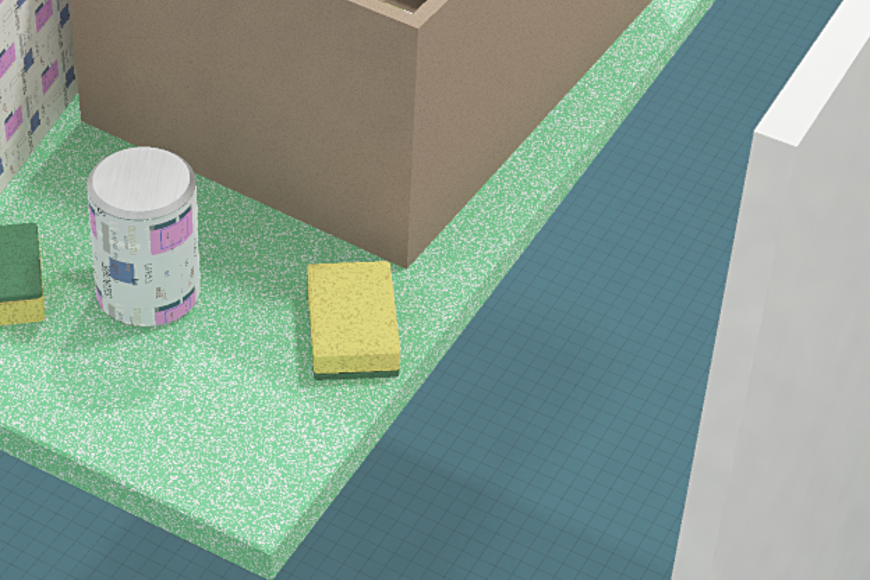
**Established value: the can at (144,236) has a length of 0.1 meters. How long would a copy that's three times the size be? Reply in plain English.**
That would be 0.3 meters.

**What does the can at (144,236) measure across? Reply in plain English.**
0.06 meters wide.

